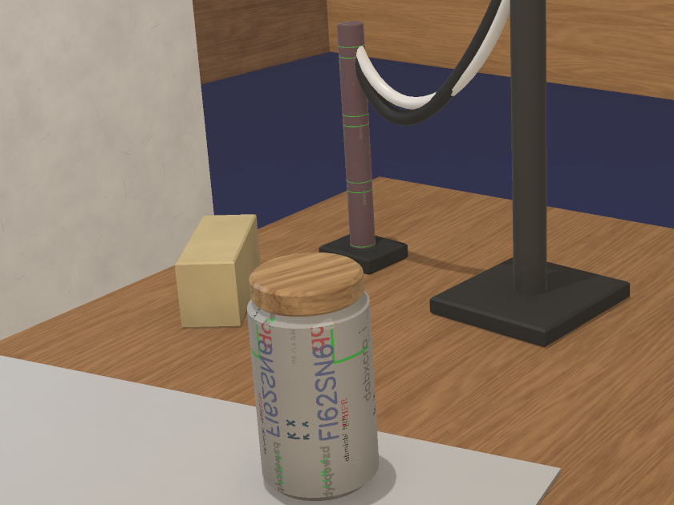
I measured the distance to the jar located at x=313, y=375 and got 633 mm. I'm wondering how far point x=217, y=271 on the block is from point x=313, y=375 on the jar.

~262 mm.

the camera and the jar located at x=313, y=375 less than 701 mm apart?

Yes.

